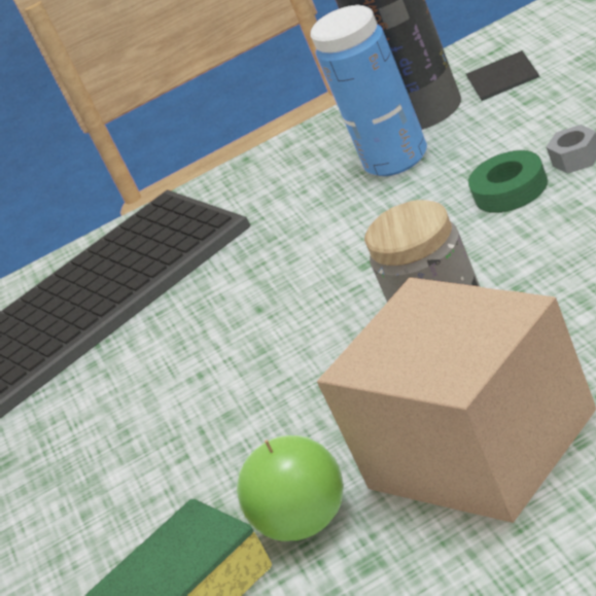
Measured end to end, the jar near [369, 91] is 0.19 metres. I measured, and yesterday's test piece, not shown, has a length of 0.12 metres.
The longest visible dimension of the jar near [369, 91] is 0.19 metres.
